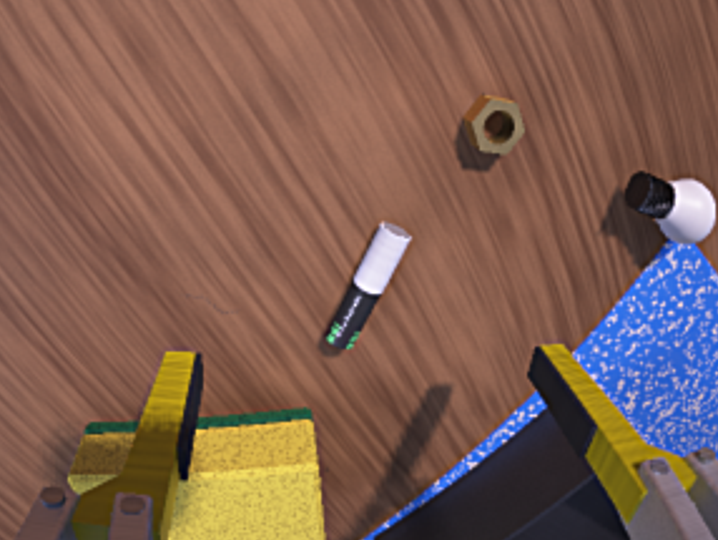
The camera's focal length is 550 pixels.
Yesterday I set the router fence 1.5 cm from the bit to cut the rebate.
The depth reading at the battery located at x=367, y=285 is 17.7 cm.
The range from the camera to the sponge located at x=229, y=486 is 18 cm.
